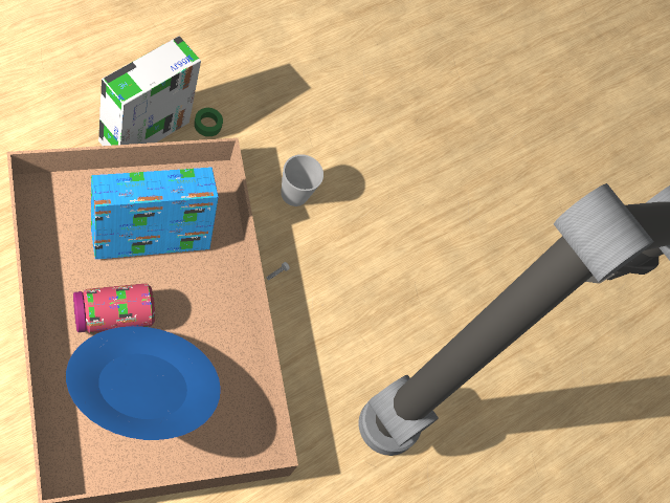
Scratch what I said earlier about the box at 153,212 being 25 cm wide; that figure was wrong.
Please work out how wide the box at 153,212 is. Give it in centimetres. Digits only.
20
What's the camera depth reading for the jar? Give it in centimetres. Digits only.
173
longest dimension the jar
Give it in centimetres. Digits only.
13
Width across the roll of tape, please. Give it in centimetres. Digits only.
5
